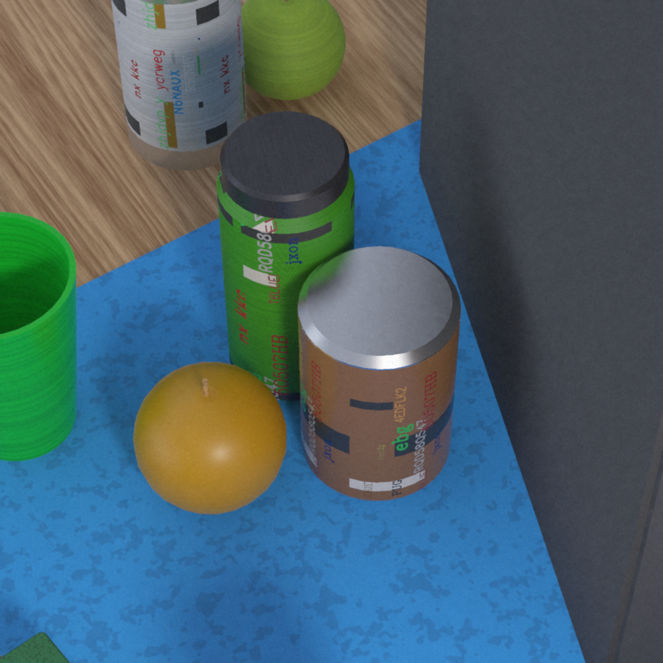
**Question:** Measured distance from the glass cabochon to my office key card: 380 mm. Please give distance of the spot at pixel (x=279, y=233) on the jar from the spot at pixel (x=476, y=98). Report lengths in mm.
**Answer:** 120 mm

